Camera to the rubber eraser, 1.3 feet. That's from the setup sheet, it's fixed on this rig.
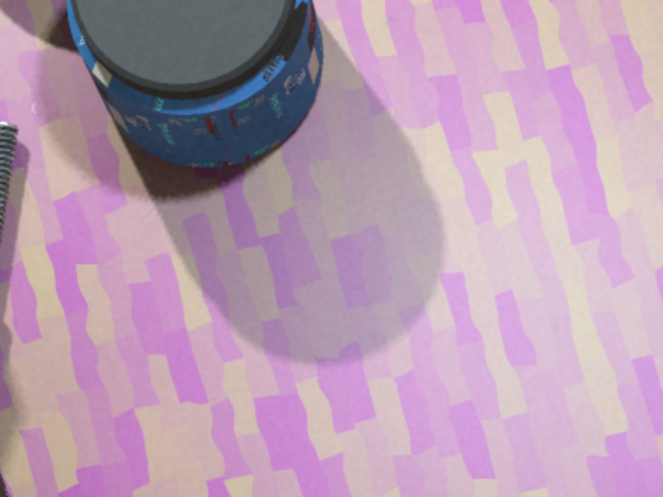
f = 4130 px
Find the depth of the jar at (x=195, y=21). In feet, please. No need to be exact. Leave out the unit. 4
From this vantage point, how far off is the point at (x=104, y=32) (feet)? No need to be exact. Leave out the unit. 4
